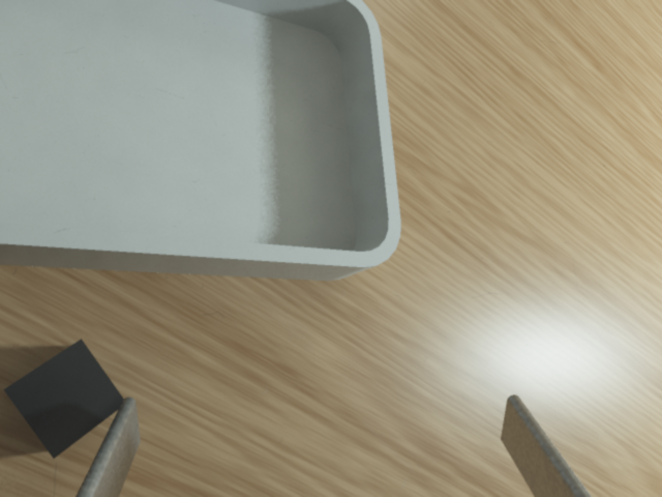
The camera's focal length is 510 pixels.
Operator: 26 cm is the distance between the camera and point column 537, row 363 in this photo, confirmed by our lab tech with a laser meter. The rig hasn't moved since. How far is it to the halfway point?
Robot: That would be 13 cm.
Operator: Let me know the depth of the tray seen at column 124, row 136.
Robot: 17.7 cm.
